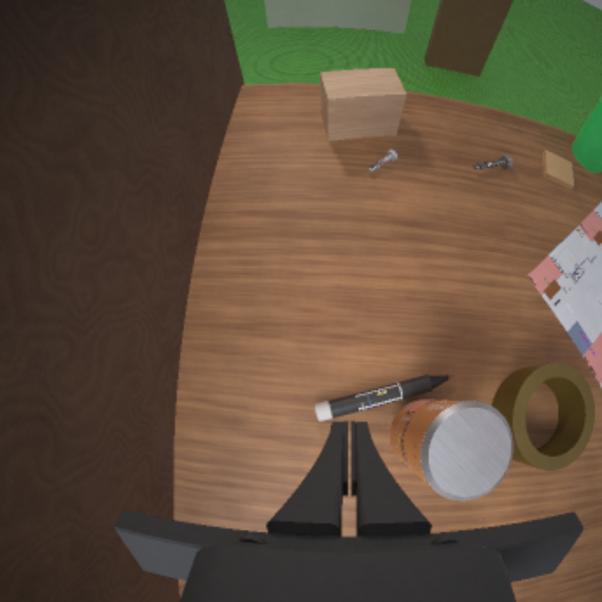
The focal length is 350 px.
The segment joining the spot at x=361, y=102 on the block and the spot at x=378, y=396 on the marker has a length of 30.3 centimeters.
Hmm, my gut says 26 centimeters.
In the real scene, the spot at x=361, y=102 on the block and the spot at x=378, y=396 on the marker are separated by 30.3 centimeters, point to point.
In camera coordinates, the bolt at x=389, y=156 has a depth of 37 centimeters.
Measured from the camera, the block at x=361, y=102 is 33.3 centimeters away.
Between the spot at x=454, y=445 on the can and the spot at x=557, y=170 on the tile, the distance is 40.3 centimeters.
